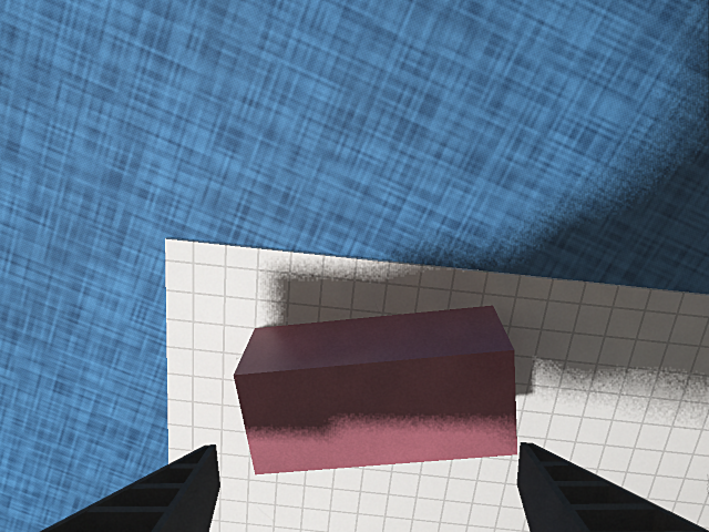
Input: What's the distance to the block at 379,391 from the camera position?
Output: It's 175 millimetres away.
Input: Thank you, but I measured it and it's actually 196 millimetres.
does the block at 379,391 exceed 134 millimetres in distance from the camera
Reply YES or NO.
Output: YES
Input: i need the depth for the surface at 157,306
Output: That's 231 millimetres.
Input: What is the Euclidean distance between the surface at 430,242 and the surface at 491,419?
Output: I get 68 millimetres.
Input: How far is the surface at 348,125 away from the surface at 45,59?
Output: Straight line: 108 millimetres.
